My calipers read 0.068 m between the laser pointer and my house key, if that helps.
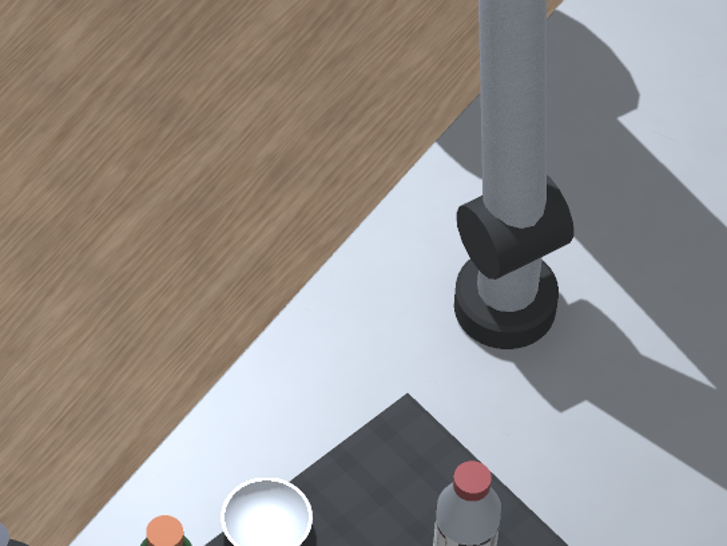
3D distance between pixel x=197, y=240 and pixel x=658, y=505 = 1.09 m
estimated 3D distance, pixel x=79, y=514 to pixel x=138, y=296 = 0.3 m
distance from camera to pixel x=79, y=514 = 3.34 m
